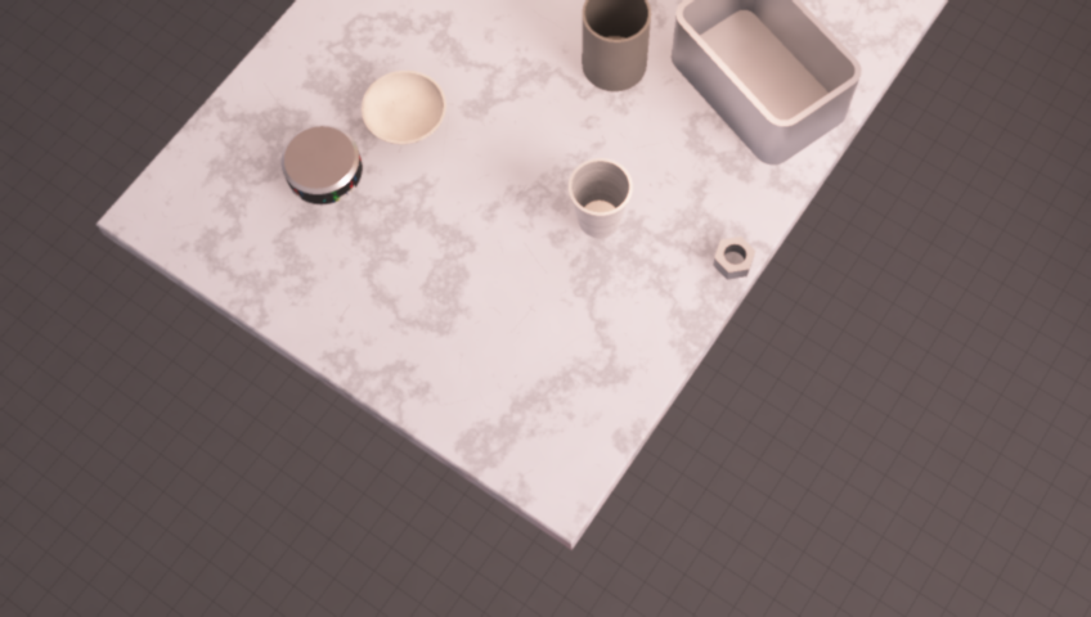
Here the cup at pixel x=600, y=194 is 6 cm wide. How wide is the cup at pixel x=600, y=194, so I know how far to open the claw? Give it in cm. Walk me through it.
Actual span ≈ 6.0 cm (given)
So the width is 6.0 cm.
